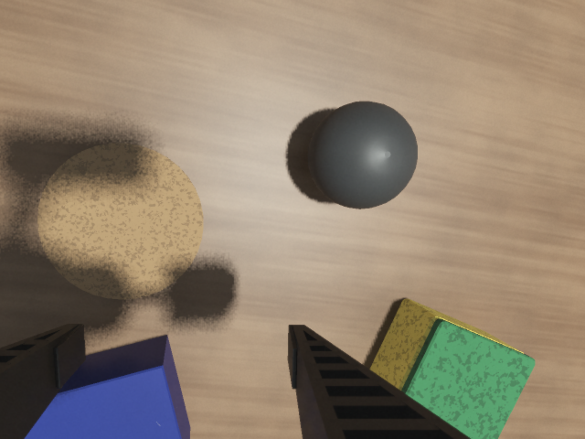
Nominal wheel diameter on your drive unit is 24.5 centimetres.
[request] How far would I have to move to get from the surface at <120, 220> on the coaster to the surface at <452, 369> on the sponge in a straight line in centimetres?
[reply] It's about 20.7 centimetres.
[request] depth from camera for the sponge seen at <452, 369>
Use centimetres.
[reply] 22.4 centimetres.
